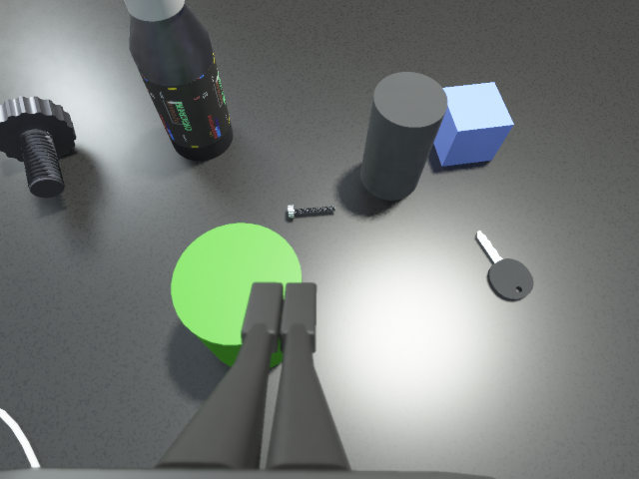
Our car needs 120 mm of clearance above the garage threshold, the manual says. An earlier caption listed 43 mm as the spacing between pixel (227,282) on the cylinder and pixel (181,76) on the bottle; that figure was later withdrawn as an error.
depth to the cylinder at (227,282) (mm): 199
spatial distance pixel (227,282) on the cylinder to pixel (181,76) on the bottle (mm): 128
